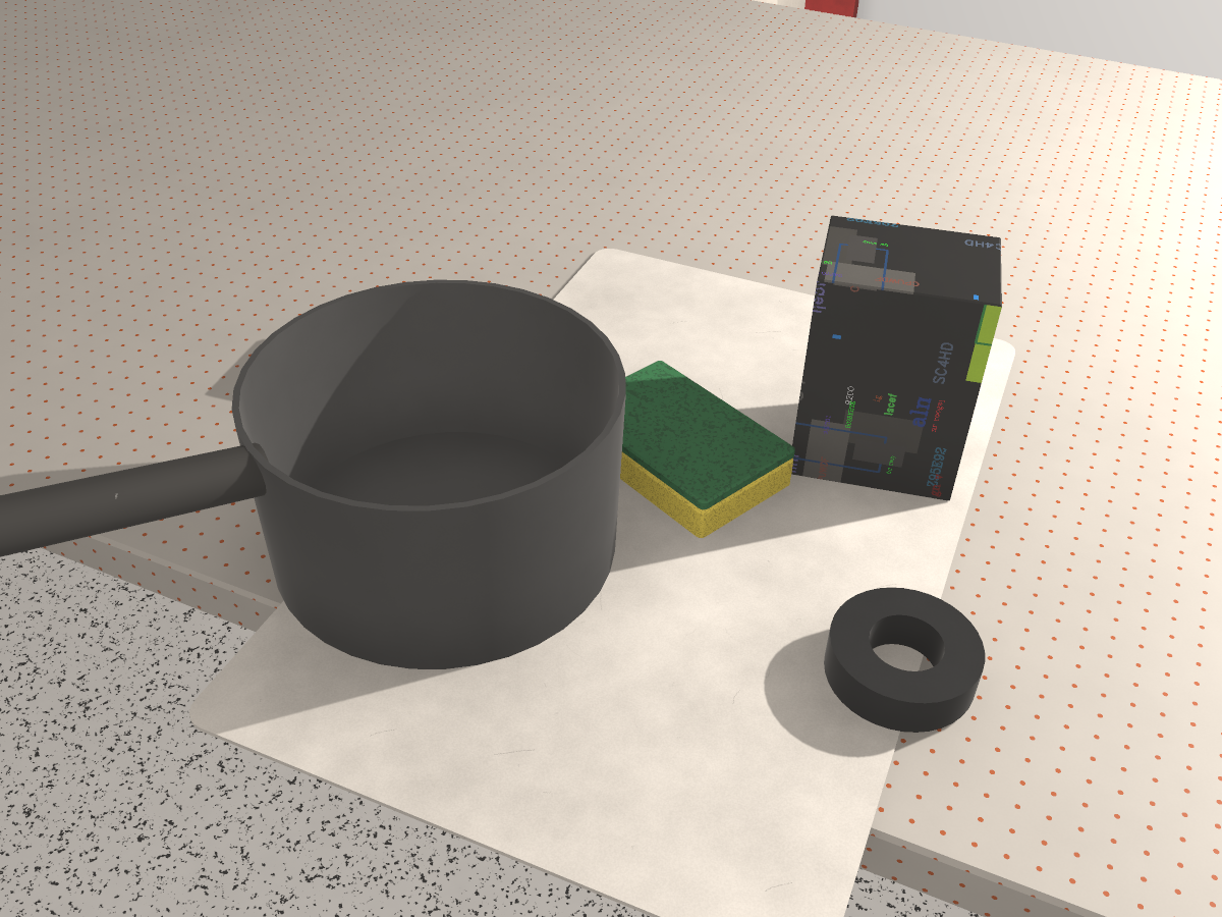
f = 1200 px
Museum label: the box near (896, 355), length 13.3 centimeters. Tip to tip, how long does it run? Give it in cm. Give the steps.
Real size: about 13.3 cm (from the question)
So the length is 13.3 cm.
